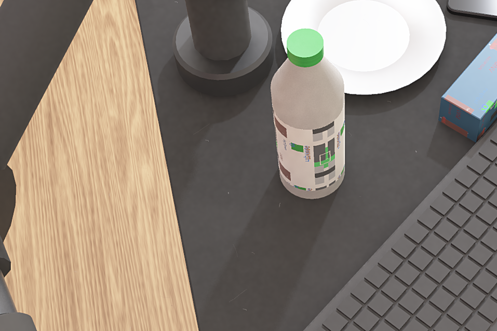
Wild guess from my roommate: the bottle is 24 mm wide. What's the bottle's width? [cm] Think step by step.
Depth ≈ 87.2 cm
Opposite edges: (273, 114), (344, 112)
Size in pixels = √((344 - 273)² + (114 - 112)²) = 71 px
Focal length ≈ 1020 px
Actual size = depth × size in pixels / focal length = 87.2 × 71 / 1020 = 6.1 cm
